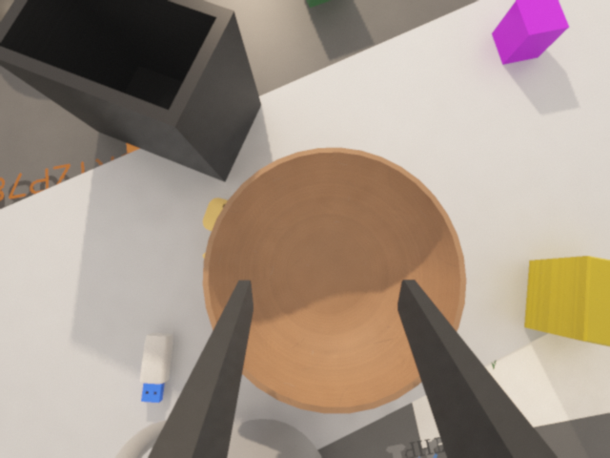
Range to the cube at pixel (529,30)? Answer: ~198 mm.
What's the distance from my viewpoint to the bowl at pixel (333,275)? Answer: ~198 mm.
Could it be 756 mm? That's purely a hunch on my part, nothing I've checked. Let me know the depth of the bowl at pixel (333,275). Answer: ~198 mm.
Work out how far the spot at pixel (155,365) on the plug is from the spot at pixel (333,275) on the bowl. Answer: ~127 mm.
